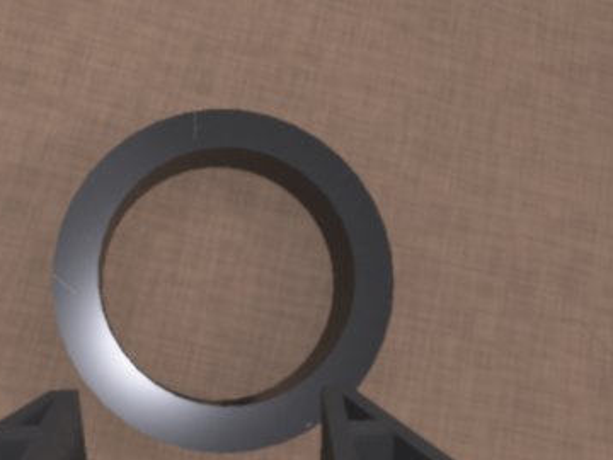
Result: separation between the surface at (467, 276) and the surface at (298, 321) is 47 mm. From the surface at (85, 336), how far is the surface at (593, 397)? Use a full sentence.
A string stretched from the surface at (85, 336) to the surface at (593, 397) would measure 130 mm.
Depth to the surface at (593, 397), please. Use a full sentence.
Along the camera's viewing axis, the surface at (593, 397) is 181 mm out.
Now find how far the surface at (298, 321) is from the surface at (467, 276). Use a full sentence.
The surface at (467, 276) and the surface at (298, 321) are 47 mm apart.
